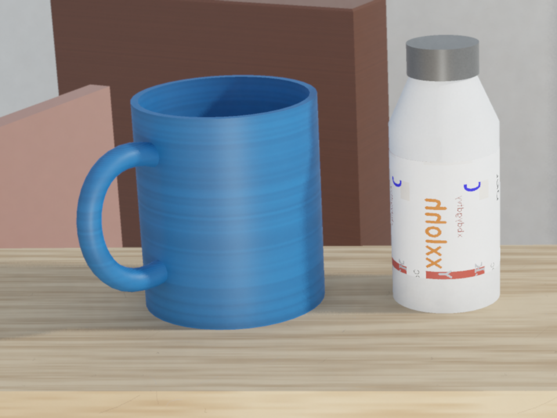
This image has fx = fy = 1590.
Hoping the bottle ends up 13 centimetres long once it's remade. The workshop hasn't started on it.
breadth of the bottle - 4.5 centimetres.
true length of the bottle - 11.5 centimetres.
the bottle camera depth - 64.3 centimetres.
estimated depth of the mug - 63.4 centimetres.
